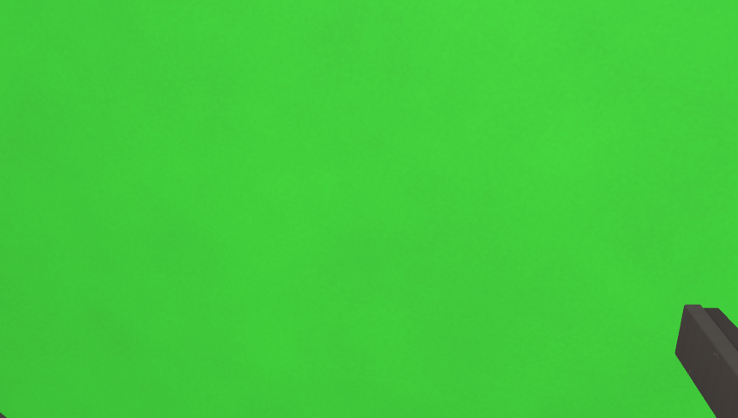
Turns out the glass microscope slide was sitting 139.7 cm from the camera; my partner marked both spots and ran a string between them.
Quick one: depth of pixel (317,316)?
Close to 15.9 cm.
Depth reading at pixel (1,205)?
16.6 cm, roughly.
